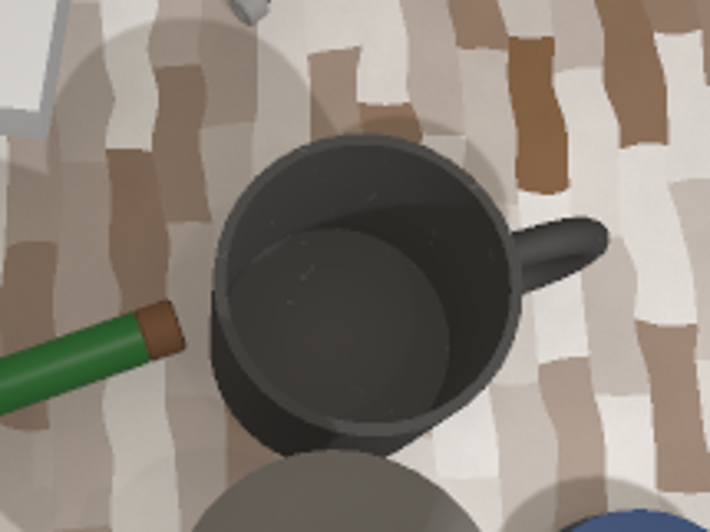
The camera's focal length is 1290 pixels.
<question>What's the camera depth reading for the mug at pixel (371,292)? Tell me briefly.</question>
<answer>409 mm.</answer>
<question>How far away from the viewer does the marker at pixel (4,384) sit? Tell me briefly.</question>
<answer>Roughly 376 mm from the viewpoint.</answer>
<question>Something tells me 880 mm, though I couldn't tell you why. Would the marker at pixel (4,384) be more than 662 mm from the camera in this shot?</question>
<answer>nope</answer>
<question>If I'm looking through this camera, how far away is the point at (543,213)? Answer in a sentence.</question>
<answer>That's 427 mm.</answer>
